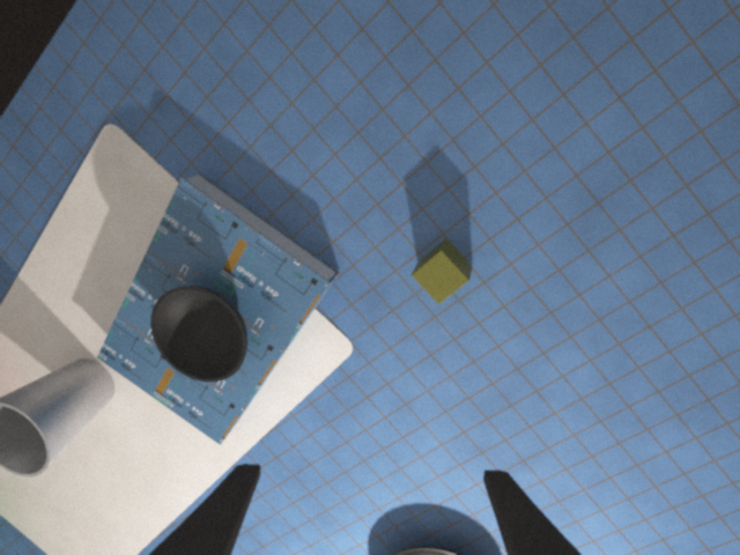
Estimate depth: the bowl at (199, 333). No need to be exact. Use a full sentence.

The z-distance from the camera to the bowl at (199, 333) is 48 centimeters.

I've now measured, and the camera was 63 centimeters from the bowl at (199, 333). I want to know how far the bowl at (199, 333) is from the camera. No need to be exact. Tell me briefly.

The bowl at (199, 333) is at a depth of 63 centimeters.

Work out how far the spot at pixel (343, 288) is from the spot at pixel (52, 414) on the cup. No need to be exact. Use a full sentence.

Taking depth into account, the spot at pixel (52, 414) on the cup and the spot at pixel (343, 288) are 37 centimeters apart.

